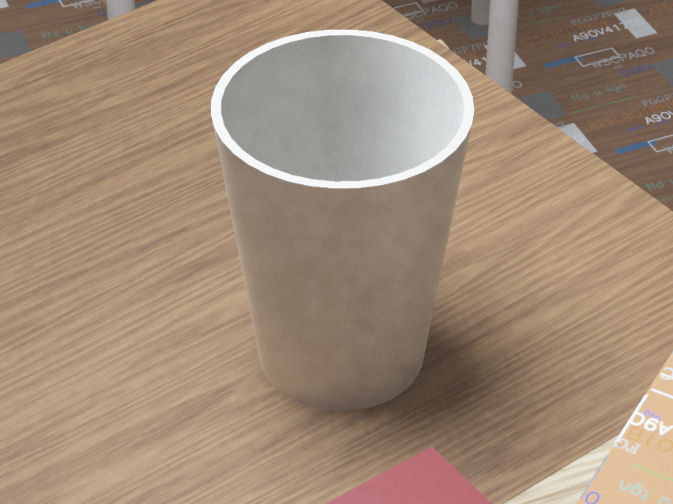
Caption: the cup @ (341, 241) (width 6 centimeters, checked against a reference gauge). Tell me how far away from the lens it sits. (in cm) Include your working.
Physical size = 6.0 cm, as given
Edges: (228, 195), (447, 241)
Size in pixels = √((447 - 228)² + (241 - 195)²) = 224 px
Focal length ≈ 1980 px
Depth = focal length · physical size / size in pixels = 1980 · 6.0 / 224 = 53.0 cm
